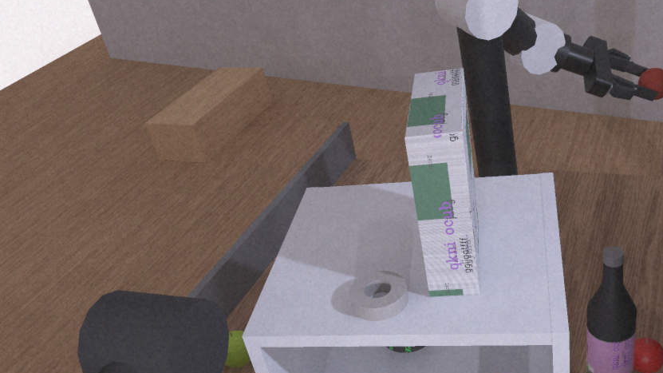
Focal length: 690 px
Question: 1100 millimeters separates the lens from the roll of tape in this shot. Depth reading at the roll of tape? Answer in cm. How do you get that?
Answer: Depth = 110.0 cm (as stated)
No estimate is needed, so the answer is 110.0 cm.
